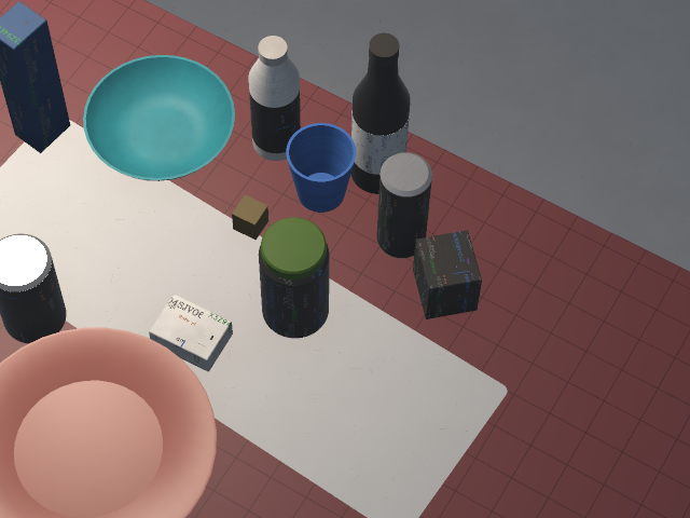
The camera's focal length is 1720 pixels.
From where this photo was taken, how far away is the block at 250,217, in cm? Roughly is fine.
About 184 cm.

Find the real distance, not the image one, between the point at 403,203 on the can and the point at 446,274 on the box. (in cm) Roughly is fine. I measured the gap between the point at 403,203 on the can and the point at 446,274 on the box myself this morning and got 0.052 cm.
I think there's been a mix-up: it looks like 9 cm, not 0.052 cm.

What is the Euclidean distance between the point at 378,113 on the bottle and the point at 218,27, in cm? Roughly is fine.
About 107 cm.

